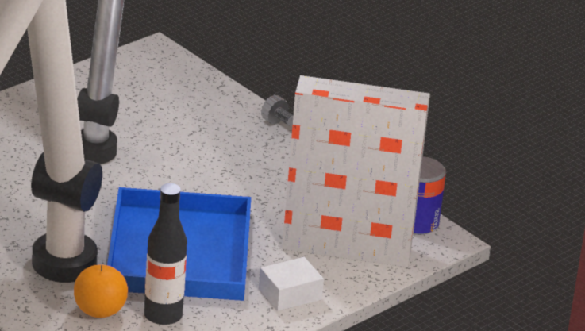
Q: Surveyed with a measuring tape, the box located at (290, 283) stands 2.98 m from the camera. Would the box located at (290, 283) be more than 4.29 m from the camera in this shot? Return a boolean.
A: False
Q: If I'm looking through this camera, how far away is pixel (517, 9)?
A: Approximately 4.88 m
